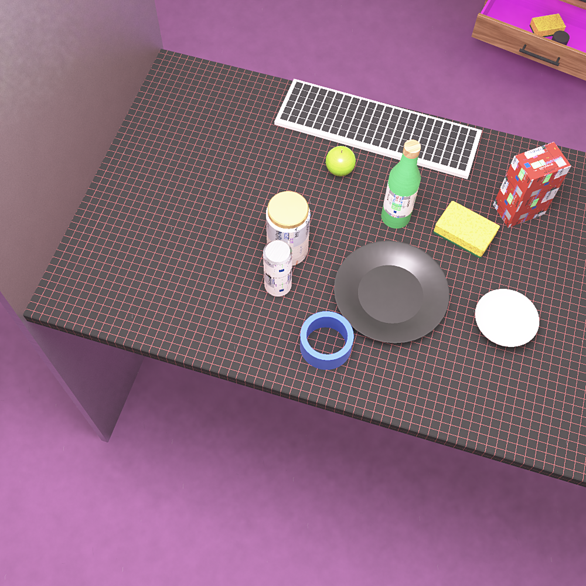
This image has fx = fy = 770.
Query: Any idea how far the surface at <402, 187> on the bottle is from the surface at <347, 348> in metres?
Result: A straight line from the surface at <402, 187> on the bottle to the surface at <347, 348> would be 0.3 m long.
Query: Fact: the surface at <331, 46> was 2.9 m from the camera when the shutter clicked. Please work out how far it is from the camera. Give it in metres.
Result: The surface at <331, 46> sits 2.9 m from the camera.
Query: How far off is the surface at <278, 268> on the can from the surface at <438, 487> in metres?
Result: The surface at <278, 268> on the can and the surface at <438, 487> are 1.1 m apart.
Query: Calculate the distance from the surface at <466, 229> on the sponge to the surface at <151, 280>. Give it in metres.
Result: A straight line from the surface at <466, 229> on the sponge to the surface at <151, 280> would be 0.6 m long.
